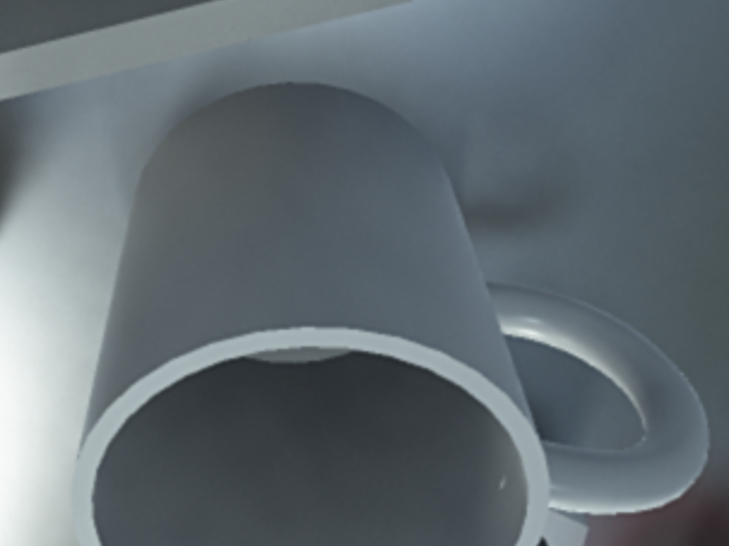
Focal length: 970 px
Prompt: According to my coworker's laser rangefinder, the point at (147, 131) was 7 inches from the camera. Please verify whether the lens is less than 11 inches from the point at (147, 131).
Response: yes

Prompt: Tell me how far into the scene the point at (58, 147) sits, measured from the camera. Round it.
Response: around 7 inches

